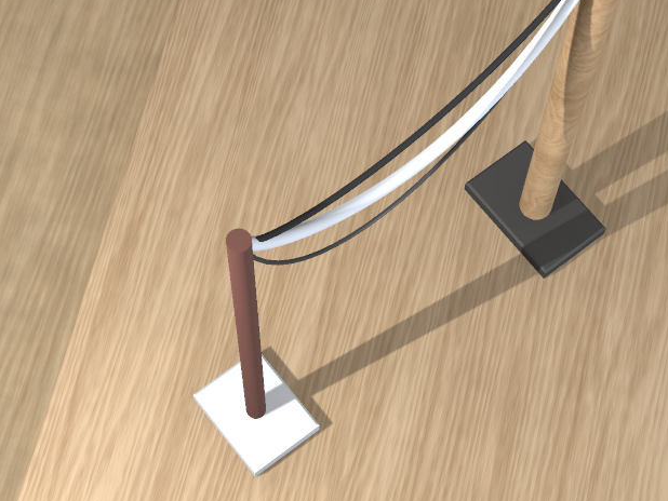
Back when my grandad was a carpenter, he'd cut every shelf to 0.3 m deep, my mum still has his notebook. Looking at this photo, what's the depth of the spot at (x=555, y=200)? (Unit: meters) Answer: 1.4
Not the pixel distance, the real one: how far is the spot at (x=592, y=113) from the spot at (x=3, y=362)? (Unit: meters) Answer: 1
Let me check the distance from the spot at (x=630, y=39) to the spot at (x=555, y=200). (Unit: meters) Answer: 0.2
